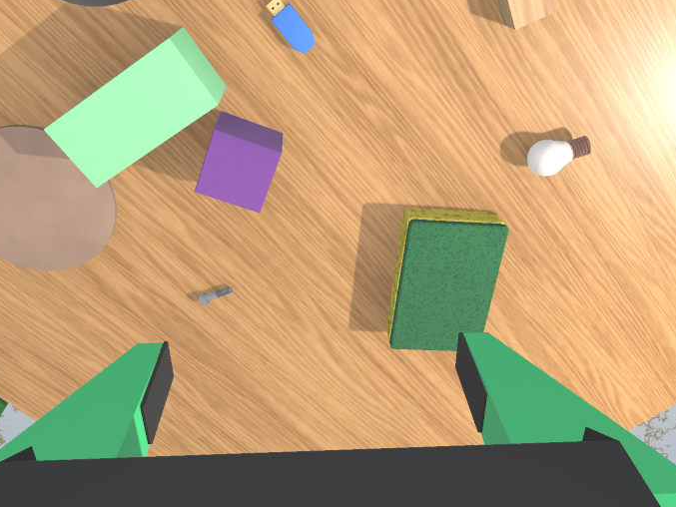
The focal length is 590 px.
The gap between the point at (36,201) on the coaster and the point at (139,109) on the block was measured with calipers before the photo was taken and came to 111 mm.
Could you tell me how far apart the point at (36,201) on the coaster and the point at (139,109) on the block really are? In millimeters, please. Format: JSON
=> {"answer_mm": 111}
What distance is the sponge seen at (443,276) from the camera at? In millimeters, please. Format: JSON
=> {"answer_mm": 381}
